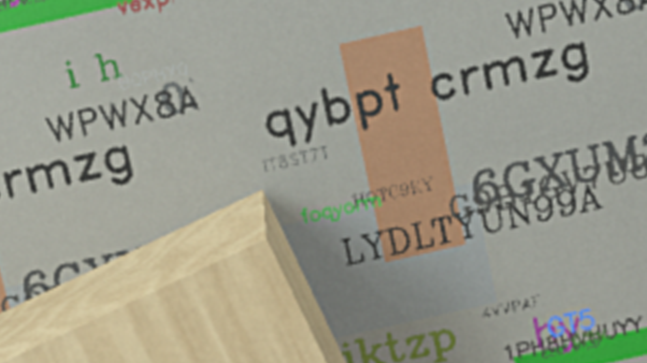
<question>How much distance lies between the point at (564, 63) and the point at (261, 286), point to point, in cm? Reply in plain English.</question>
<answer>Straight-line distance, the point at (564, 63) to the point at (261, 286): 5.1 cm.</answer>
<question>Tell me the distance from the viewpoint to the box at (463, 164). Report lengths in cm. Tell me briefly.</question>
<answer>The box at (463, 164) is at a depth of 11.7 cm.</answer>
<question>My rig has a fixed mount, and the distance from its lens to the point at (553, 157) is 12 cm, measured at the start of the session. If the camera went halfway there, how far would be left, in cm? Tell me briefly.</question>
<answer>It works out to 6 cm.</answer>
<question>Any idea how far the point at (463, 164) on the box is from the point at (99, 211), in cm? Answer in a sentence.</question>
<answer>The vector from the point at (463, 164) on the box to the point at (99, 211) has a length of 4.4 cm.</answer>
